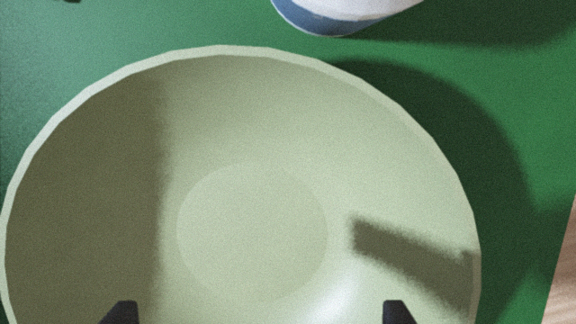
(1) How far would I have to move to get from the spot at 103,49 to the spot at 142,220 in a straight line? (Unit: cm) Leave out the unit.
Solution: 8.3
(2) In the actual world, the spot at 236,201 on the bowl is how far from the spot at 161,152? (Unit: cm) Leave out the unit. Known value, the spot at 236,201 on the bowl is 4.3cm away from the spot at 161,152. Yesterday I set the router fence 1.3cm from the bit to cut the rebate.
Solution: 4.3
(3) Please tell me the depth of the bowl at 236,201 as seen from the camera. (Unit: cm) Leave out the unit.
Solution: 19.9
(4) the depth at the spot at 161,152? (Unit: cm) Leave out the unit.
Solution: 18.3
